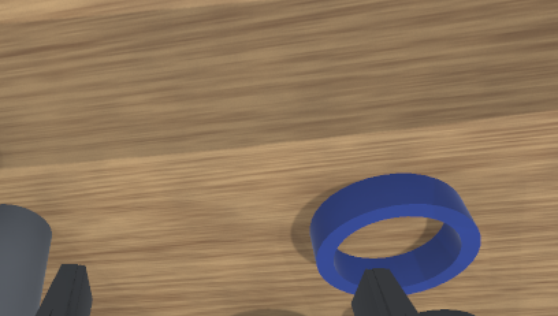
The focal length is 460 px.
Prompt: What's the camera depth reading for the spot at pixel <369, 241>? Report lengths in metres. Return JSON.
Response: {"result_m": 0.348}

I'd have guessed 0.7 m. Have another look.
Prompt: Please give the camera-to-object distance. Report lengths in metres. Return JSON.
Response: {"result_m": 0.348}

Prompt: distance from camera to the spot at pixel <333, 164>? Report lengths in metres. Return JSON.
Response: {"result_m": 0.291}

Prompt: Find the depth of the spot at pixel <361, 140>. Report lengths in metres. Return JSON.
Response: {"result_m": 0.28}

